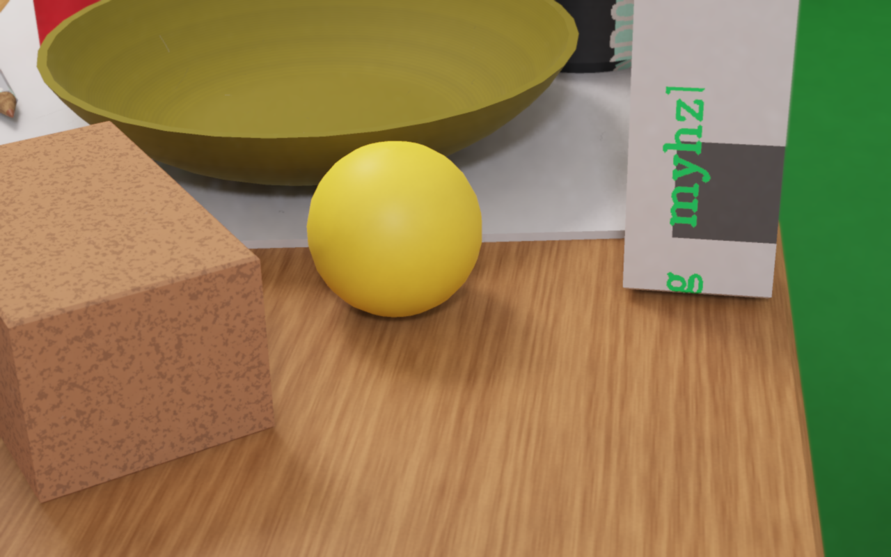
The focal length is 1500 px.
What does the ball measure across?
43 mm

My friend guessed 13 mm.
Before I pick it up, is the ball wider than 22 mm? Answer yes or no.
yes

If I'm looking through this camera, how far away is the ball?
358 mm

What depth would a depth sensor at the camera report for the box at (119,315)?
308 mm

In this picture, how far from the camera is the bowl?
523 mm

